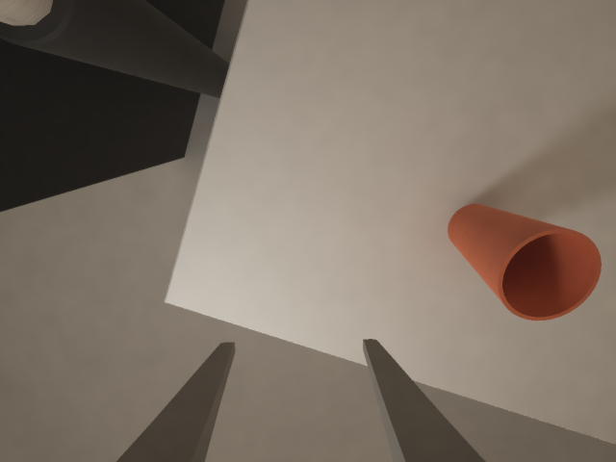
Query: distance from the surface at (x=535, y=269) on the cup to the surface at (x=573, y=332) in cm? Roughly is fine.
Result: That's roughly 17 cm.
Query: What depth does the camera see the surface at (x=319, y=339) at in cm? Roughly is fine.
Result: The surface at (x=319, y=339) sits about 37 cm away.
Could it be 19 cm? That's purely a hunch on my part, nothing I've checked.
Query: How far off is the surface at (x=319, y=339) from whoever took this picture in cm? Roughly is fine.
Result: Roughly 37 cm.
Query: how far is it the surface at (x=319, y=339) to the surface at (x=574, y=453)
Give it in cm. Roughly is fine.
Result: 178 cm
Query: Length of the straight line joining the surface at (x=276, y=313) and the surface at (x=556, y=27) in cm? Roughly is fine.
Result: Somewhere around 36 cm.
